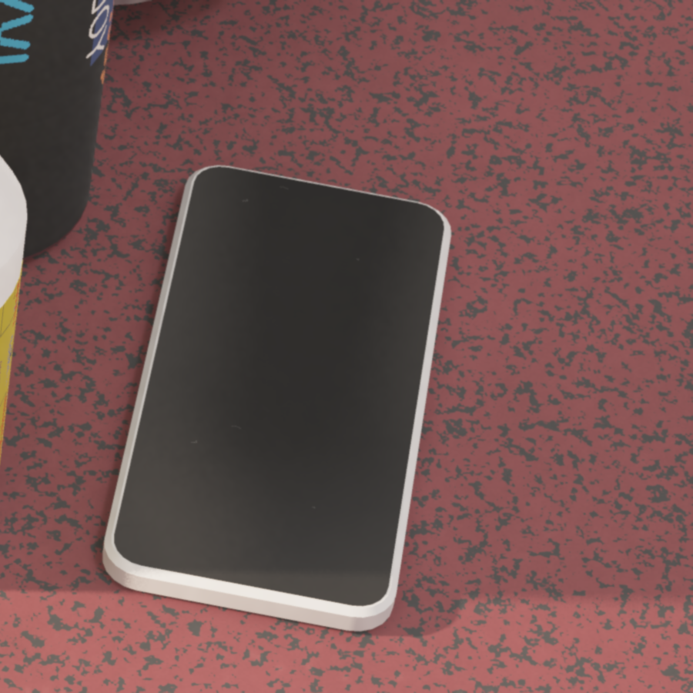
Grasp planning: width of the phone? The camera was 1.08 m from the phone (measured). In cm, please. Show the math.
Depth: about 108.0 cm (given)
Edge pixels: (143, 370), (421, 423)
Apparent size = sqrt((421 - 143)^2 + (423 - 370)^2) = 283 px
Focal length: about 3810 px
Physical size = depth * apparent size / focal length = 108.0 * 283 / 3810 = 8.0 cm
